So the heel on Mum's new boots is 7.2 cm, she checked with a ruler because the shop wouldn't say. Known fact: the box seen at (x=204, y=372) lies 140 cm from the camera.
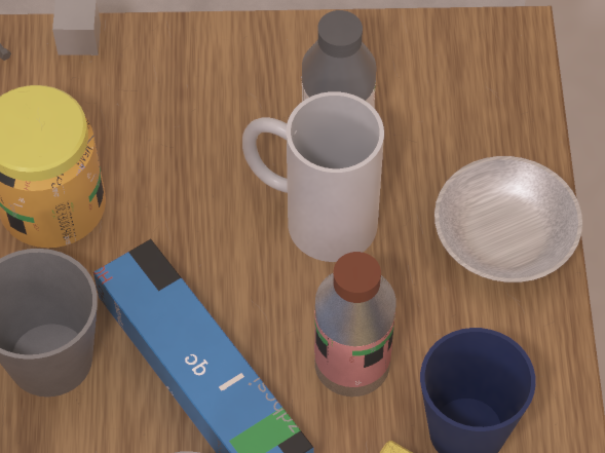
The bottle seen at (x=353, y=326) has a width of 6.5 cm.
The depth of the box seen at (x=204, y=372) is 140 cm.
